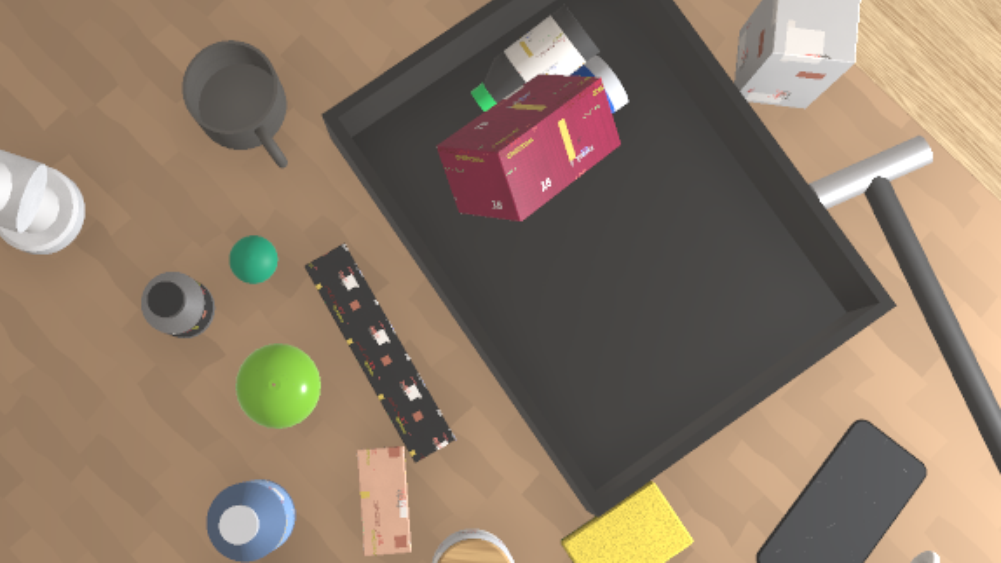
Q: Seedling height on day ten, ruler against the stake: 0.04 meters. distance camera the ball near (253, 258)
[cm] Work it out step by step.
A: Physical size ≈ 4.1 cm
Edge pixels: (229, 259), (276, 259)
Apparent size = 276 - 229 = 47 px
Focal length ≈ 1710 px
Distance = focal length * physical size / apparent size = 1710 * 4.1 / 47 = 149.2 cm
